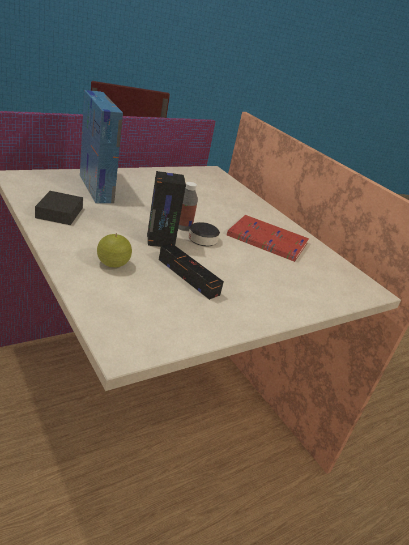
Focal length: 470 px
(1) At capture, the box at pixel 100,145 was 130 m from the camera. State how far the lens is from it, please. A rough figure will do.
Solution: It looks closer to 132 centimetres, so I'd double-check that 130 m.
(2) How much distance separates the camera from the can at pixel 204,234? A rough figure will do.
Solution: Maybe 130 centimetres.
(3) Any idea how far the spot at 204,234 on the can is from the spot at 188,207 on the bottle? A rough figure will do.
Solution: Just about 10 centimetres.
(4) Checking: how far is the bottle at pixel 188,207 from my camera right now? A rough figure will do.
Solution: Estimated at 134 centimetres.
